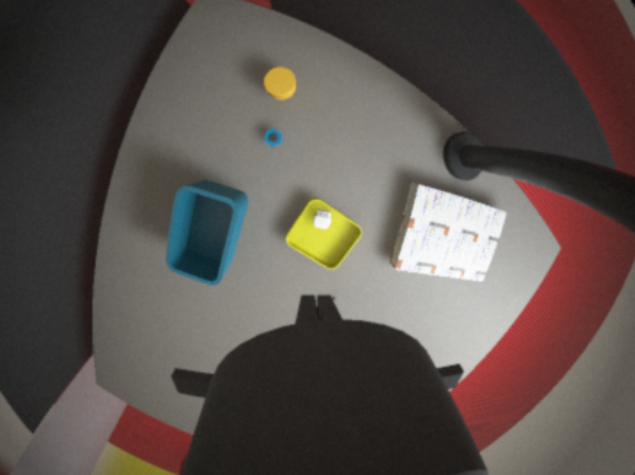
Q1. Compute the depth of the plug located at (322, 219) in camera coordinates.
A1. Approximately 42 centimetres.

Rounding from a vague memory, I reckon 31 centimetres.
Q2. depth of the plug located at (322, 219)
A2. Approximately 42 centimetres.

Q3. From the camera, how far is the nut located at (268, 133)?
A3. Approximately 36.8 centimetres.

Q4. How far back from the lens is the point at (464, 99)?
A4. Approximately 59.6 centimetres.

